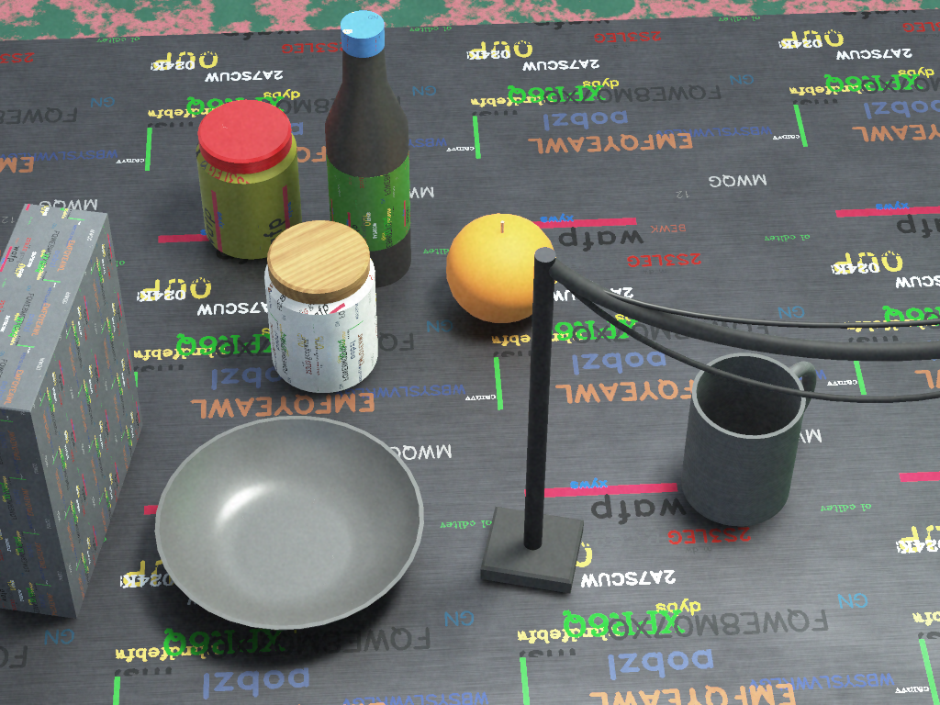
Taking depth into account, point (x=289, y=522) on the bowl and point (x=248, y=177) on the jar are 27 centimetres apart.
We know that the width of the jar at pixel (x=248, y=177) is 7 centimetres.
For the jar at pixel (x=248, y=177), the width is 7 centimetres.
